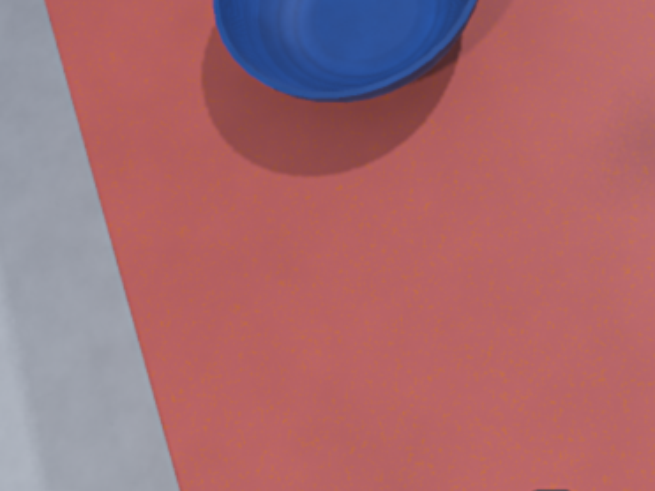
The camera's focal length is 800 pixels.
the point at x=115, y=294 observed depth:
1.17 m
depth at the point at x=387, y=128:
0.37 m
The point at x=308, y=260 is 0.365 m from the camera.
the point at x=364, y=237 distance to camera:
0.359 m
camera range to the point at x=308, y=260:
0.365 m
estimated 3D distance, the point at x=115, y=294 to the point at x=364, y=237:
0.871 m
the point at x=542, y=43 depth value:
0.356 m
